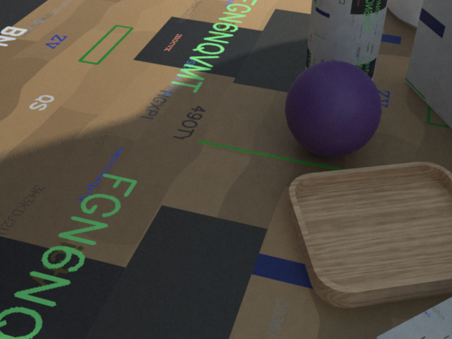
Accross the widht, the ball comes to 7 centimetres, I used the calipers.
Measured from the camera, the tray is 37 centimetres away.
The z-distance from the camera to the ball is 39 centimetres.
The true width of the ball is 7 centimetres.
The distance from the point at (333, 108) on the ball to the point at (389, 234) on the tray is 9 centimetres.
